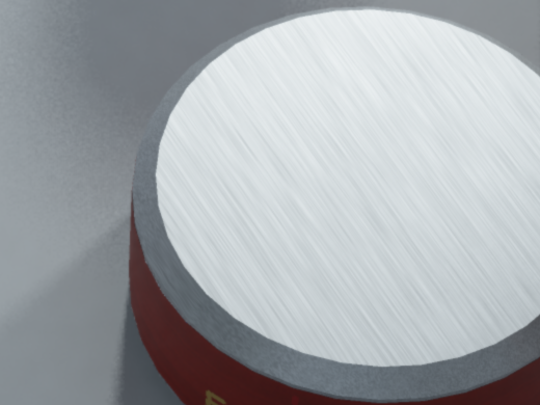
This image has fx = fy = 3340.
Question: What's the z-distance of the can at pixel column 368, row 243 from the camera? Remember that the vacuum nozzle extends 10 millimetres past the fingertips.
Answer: 574 millimetres

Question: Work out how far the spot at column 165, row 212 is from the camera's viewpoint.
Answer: 576 millimetres

